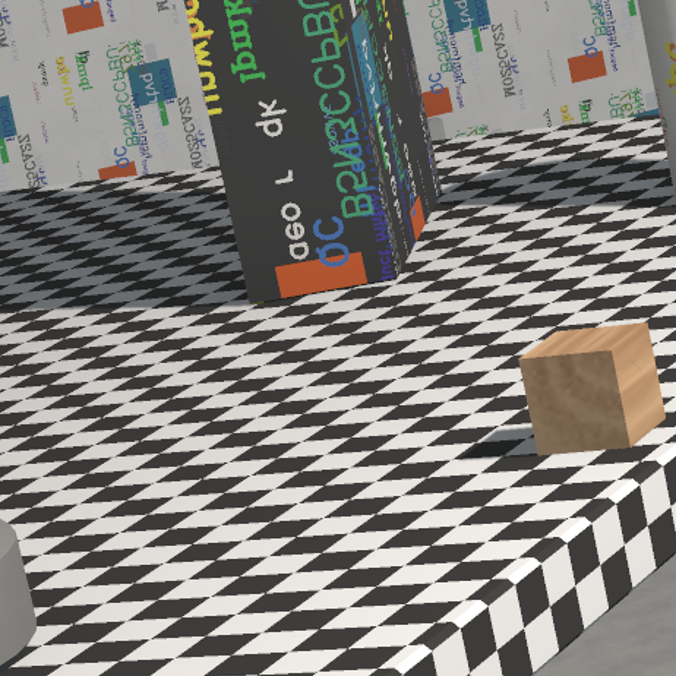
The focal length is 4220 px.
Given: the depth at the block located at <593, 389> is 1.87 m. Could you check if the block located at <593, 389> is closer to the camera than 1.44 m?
no
